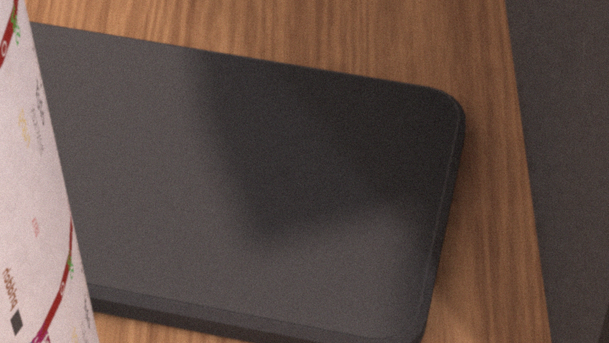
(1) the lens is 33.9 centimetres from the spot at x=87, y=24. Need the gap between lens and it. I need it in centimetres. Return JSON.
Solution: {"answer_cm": 33.9}
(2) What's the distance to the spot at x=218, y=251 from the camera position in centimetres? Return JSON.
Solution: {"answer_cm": 28.6}
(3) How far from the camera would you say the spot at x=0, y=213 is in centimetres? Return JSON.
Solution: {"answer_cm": 17.7}
